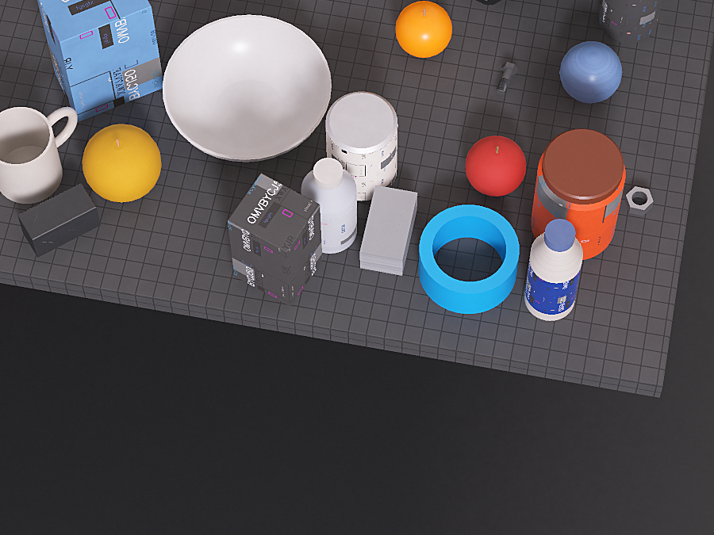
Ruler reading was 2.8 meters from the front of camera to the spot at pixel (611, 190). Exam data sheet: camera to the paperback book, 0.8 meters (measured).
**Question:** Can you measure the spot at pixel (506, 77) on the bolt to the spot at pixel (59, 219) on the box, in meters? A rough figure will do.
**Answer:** 0.6 meters.

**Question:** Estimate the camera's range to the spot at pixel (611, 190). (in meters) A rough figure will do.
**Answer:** 2.8 meters.

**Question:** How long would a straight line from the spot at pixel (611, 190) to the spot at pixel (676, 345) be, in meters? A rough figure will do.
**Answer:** 1.4 meters.

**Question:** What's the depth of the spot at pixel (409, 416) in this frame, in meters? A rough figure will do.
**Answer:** 4.1 meters.

